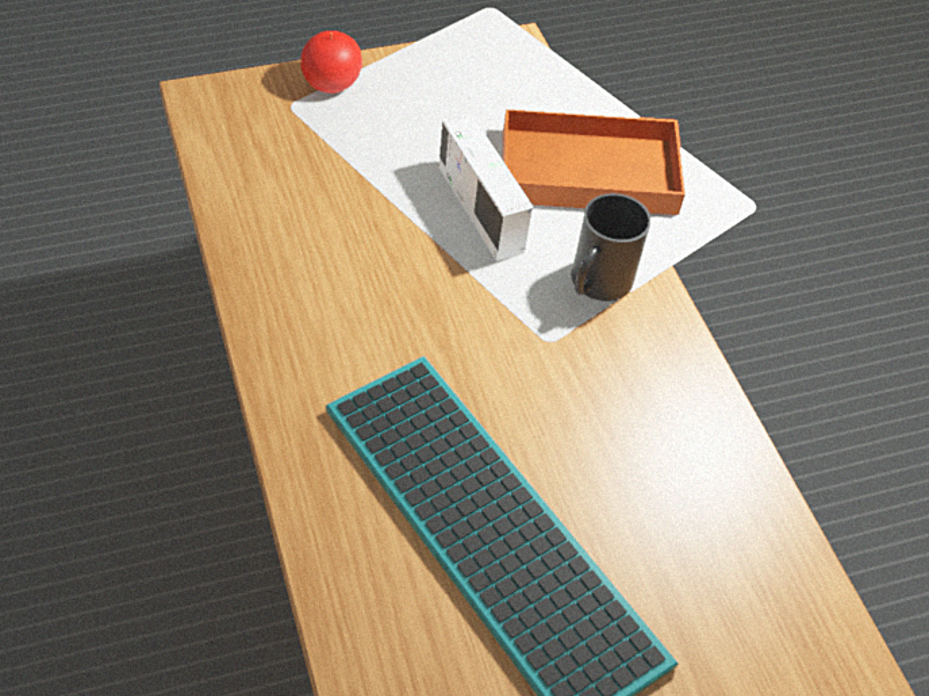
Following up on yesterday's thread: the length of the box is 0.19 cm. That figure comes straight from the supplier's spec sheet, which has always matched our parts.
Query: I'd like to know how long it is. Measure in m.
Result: It looks closer to 0.19 m, so I'd double-check that 0.19 cm.
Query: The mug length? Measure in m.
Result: 0.12 m
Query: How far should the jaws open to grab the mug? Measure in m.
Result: 0.07 m
